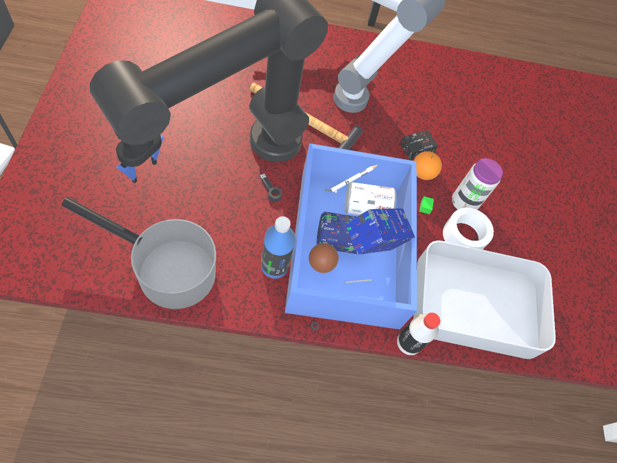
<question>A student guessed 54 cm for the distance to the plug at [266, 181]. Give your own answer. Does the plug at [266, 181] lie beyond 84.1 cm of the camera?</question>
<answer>yes</answer>
